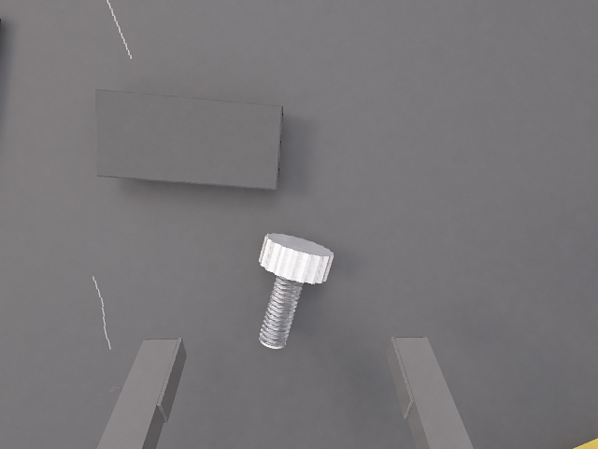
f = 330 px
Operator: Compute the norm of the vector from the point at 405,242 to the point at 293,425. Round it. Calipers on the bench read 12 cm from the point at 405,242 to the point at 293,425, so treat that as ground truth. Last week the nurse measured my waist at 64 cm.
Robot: 12 cm
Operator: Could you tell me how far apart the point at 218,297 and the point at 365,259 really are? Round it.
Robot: 8 cm
